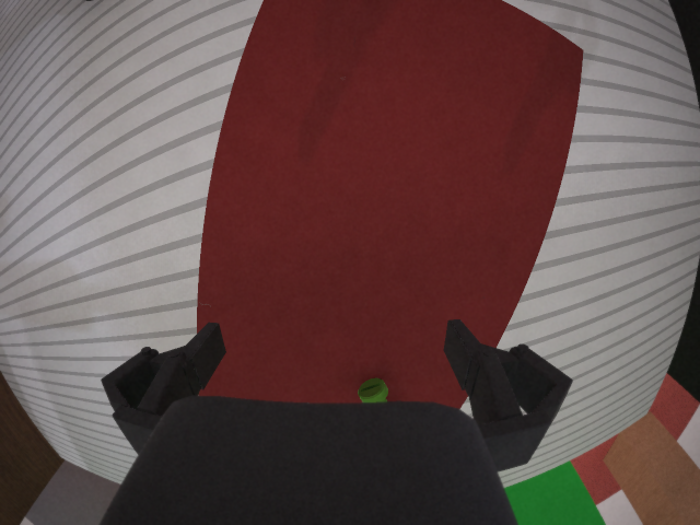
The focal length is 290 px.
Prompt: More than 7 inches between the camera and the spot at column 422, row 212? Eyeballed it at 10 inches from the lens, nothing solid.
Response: No

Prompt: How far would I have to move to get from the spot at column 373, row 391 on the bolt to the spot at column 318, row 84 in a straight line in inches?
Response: About 7 inches.

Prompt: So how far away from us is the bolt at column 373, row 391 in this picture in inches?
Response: Somewhere near 7 inches.

